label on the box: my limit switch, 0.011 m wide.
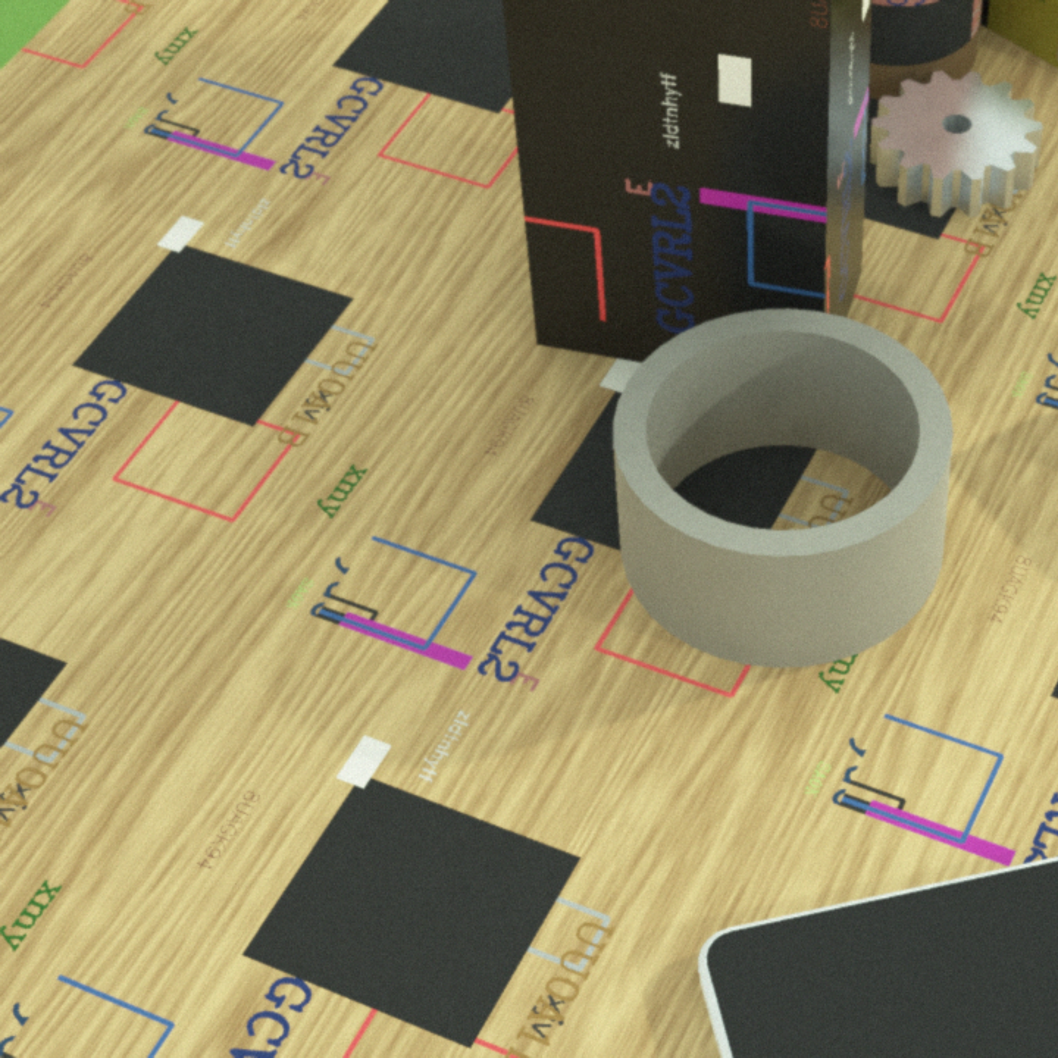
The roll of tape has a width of 0.09 m.
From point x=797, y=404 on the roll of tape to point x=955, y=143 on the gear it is 0.131 m.
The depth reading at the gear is 0.814 m.
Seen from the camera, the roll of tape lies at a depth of 0.735 m.
